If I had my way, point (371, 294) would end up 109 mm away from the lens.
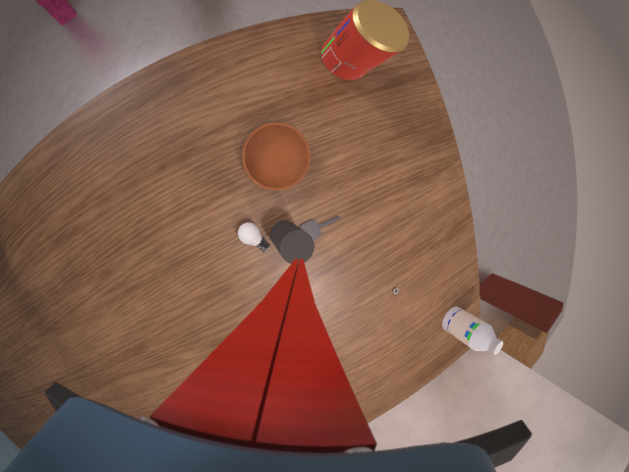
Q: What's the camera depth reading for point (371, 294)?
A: 404 mm
